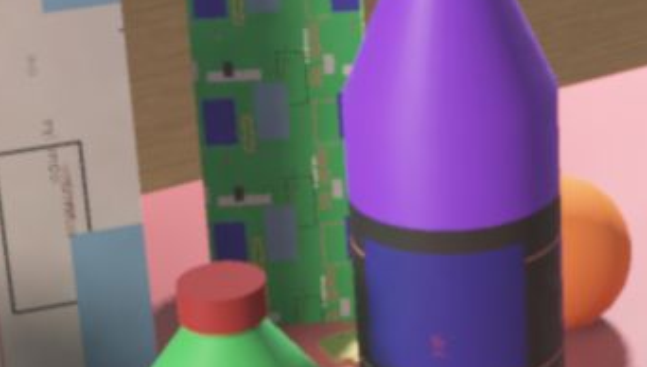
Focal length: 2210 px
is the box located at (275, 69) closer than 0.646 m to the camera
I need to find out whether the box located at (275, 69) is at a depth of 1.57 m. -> No.
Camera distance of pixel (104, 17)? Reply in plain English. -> 0.871 m.
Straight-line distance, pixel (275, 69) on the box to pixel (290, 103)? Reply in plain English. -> Estimated: 0.017 m.
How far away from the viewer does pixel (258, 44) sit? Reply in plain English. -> 0.972 m or so.
